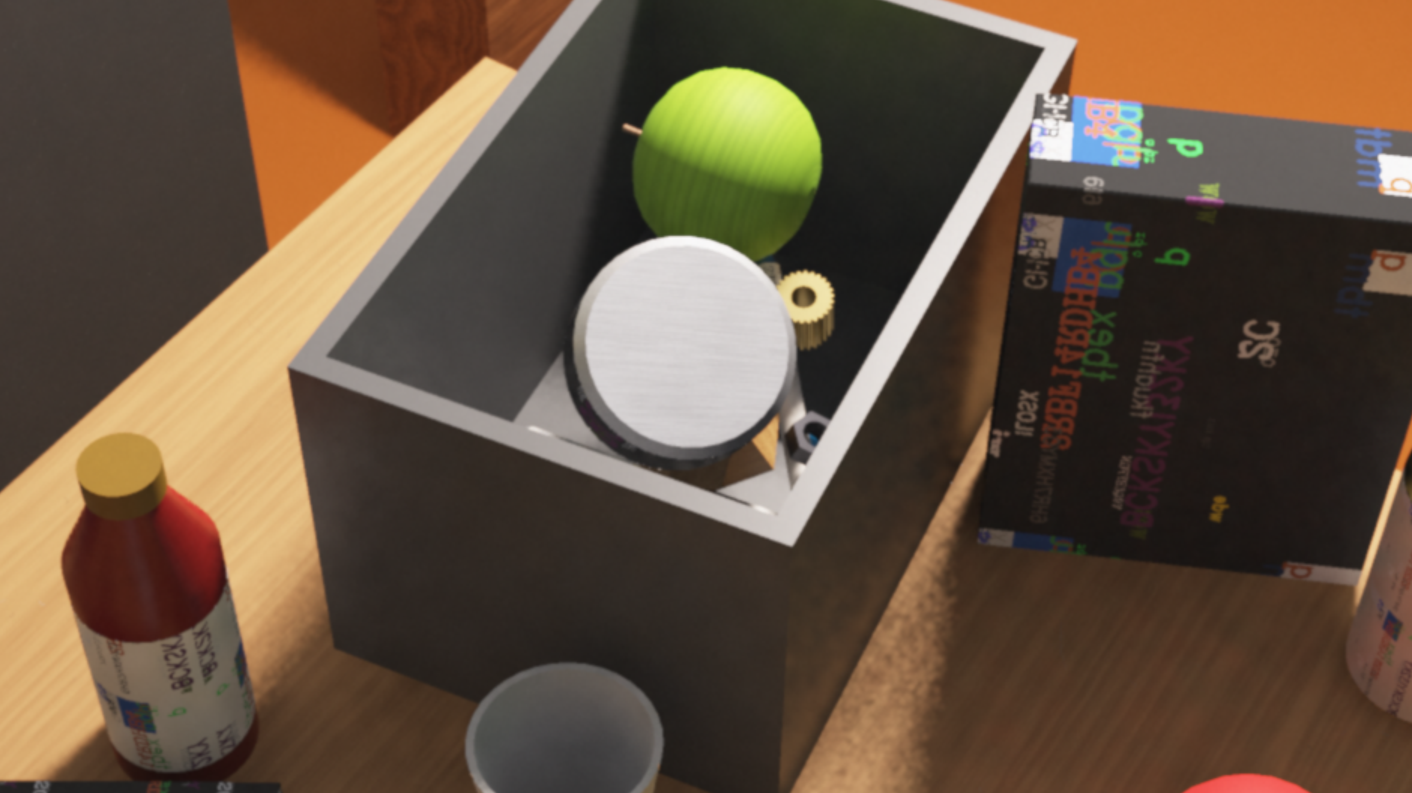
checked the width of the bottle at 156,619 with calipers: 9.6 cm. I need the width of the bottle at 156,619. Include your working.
Physical span: about 9.6 cm (as stated)
Answer: 9.6 cm
